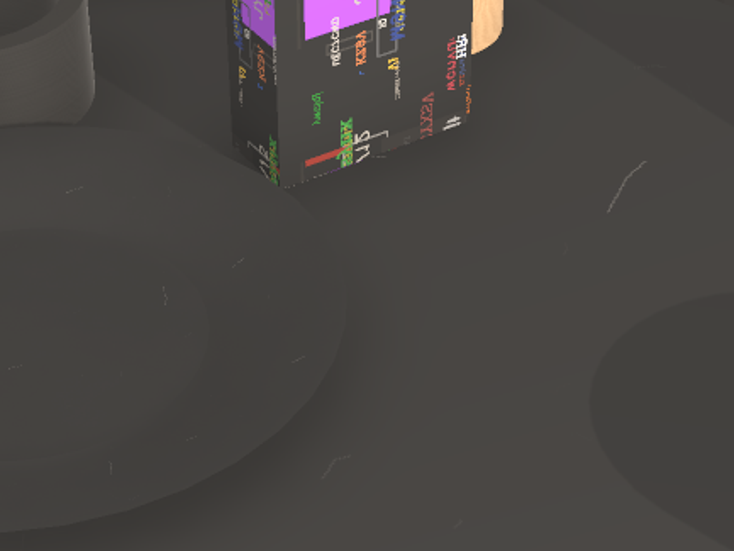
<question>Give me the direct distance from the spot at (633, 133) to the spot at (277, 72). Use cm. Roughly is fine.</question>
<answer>16 cm</answer>
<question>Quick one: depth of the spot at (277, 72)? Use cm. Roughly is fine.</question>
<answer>81 cm</answer>
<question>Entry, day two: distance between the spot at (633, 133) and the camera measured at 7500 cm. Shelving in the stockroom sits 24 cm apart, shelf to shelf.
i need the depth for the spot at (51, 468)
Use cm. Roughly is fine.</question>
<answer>70 cm</answer>
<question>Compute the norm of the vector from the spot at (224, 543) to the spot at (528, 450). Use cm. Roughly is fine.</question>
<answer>11 cm</answer>
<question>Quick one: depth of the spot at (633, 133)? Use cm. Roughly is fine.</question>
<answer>7500 cm can't be right. It looks like about 88 cm.</answer>
